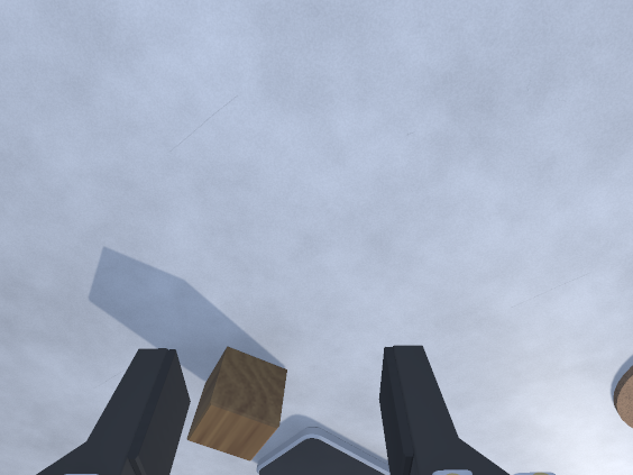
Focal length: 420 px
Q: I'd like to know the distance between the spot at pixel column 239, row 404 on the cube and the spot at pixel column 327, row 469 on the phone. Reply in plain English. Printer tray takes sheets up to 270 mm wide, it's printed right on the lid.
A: They're about 119 mm apart.
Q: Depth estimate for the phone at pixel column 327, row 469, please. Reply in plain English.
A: Approximately 300 mm.
